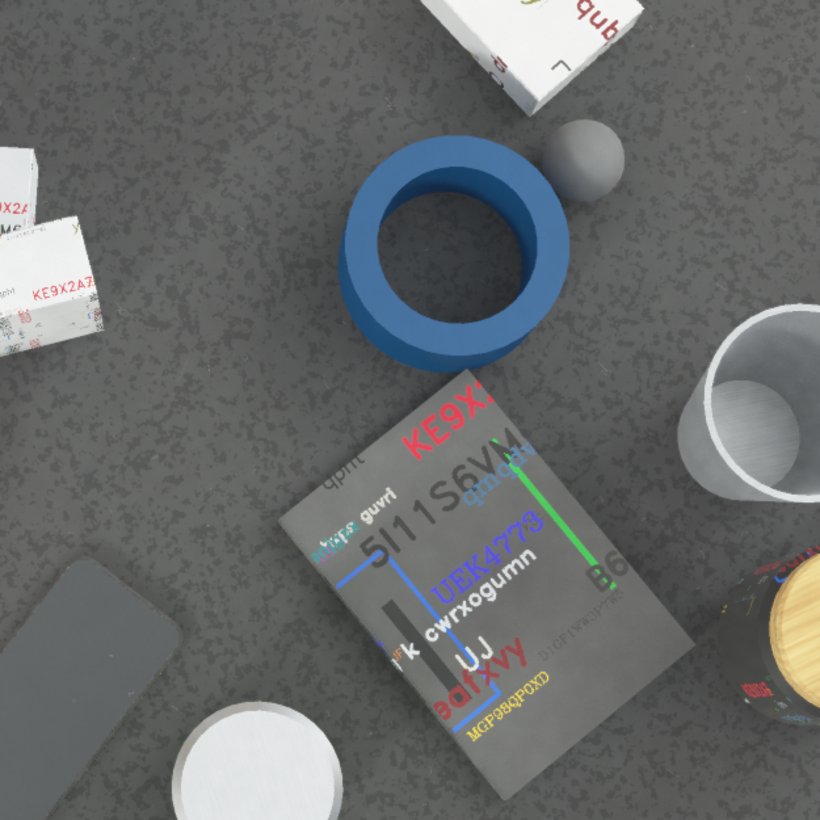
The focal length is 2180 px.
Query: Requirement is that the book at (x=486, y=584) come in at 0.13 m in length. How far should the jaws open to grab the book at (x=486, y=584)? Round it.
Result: Approx. 0.12 m.
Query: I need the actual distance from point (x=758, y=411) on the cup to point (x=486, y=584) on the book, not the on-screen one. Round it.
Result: Approx. 0.16 m.
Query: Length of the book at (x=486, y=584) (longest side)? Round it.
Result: Approx. 0.17 m.
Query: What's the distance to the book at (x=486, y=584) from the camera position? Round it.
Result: Approx. 1.05 m.
